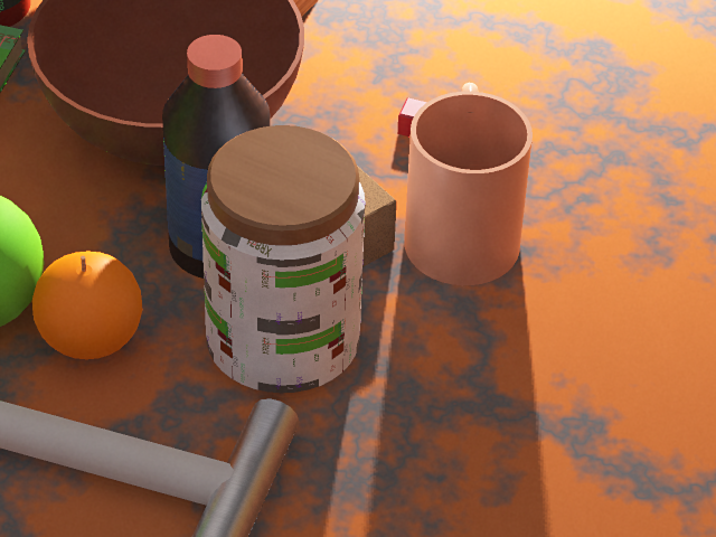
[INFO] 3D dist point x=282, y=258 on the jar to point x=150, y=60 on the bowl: 0.31 m.
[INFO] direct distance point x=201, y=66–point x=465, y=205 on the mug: 0.171 m.
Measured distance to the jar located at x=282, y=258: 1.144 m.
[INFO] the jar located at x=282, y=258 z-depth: 1.144 m.
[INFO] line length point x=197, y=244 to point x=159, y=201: 0.074 m.
